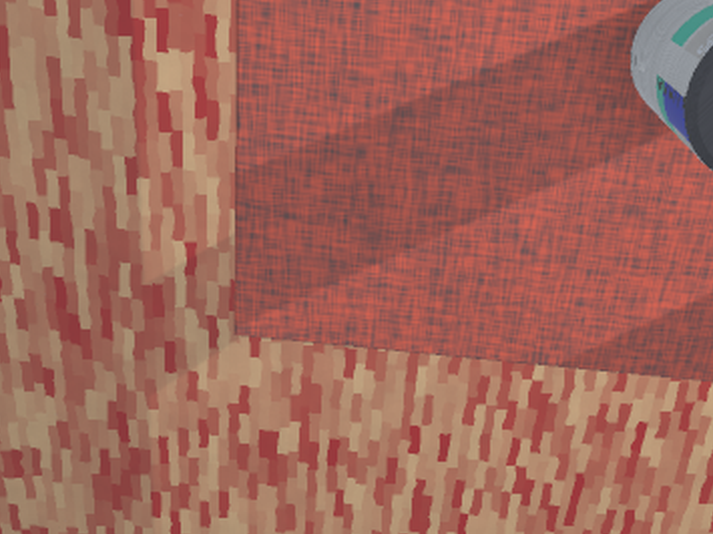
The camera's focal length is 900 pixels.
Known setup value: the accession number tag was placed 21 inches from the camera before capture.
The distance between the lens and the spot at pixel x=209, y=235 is 53.9 inches.
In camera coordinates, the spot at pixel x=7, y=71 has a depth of 51.3 inches.
